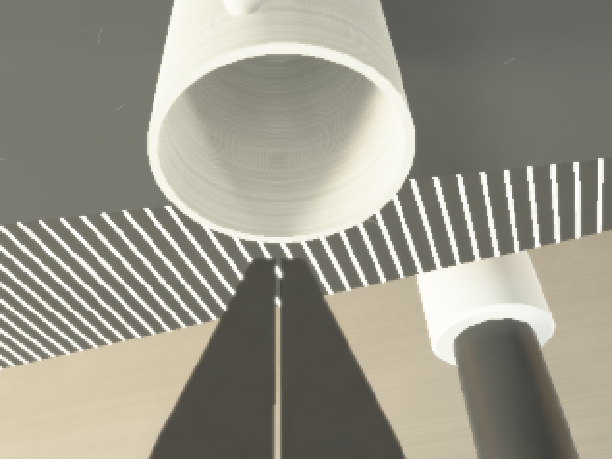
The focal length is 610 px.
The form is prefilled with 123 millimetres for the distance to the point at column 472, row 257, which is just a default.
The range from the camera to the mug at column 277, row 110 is 260 millimetres.
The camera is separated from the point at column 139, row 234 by 383 millimetres.
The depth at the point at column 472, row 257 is 418 millimetres.
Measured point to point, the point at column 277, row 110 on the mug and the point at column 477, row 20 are 104 millimetres apart.
